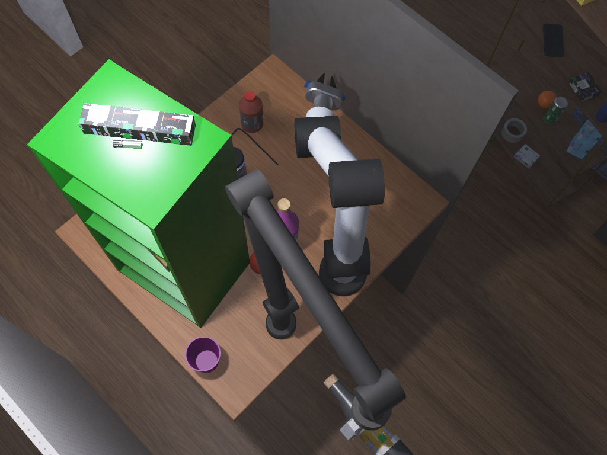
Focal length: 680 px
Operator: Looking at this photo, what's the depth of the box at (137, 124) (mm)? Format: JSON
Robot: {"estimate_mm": 1192}
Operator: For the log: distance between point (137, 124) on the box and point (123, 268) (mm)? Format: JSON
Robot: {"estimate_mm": 751}
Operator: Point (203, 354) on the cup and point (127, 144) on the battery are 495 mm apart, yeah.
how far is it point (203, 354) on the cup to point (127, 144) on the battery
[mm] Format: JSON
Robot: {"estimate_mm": 495}
